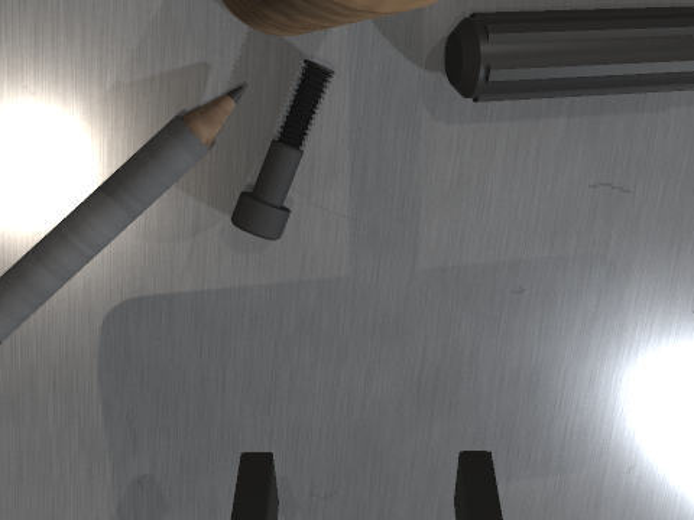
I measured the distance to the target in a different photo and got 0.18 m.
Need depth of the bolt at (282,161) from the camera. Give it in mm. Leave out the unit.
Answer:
168
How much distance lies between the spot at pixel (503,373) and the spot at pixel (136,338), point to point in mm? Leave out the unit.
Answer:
99
